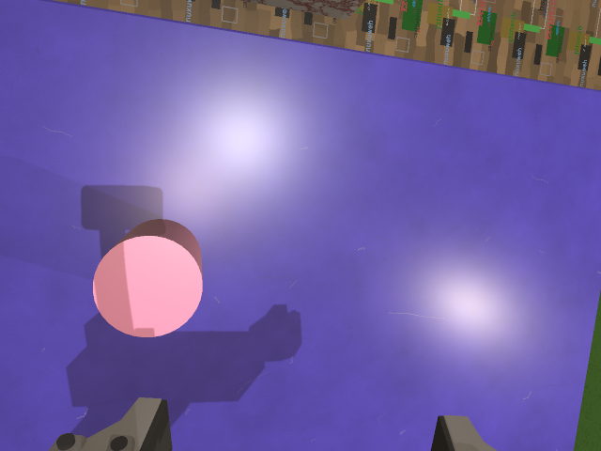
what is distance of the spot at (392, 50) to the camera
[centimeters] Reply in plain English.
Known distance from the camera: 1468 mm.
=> It's 146.8 cm.
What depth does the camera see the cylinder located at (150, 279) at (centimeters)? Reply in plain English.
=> It's 27.2 cm away.
